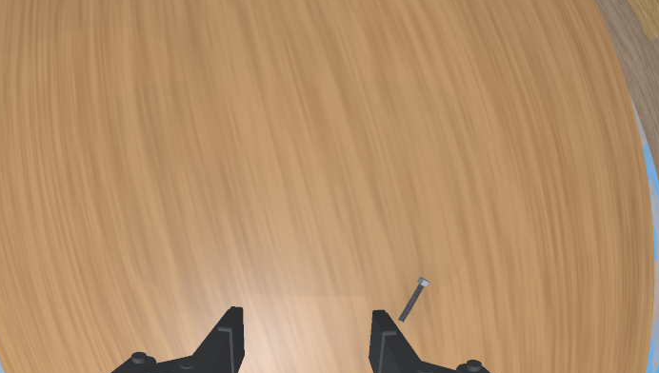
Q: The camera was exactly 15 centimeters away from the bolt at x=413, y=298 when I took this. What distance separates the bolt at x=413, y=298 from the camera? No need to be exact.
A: The stated value is 15 centimeters.
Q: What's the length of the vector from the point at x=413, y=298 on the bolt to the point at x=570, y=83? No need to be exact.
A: It comes to 15 centimeters.
